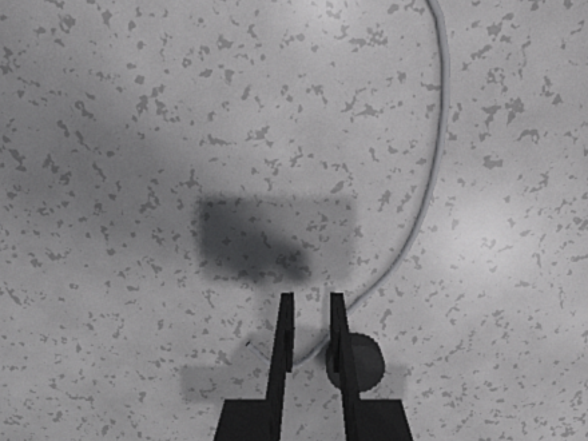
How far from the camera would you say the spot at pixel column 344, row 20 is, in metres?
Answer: Around 0.155m.
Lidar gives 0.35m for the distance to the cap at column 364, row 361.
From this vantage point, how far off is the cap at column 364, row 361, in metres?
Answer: From what you told me, 0.35m.
